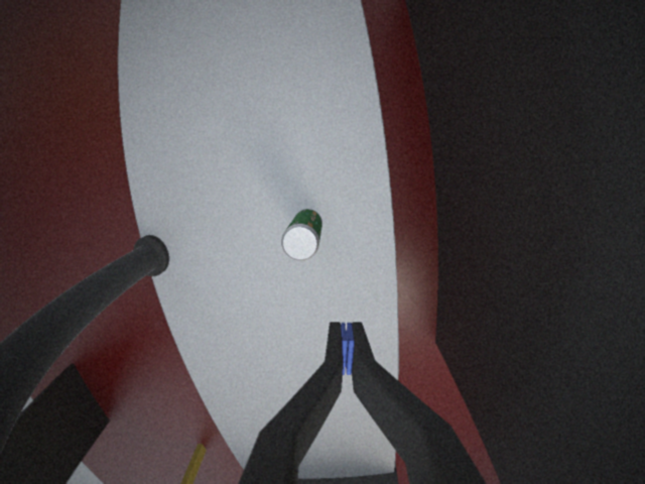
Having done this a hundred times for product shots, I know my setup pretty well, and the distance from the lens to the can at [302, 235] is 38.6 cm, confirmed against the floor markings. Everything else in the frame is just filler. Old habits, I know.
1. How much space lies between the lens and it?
It's 38.6 cm, as stated.
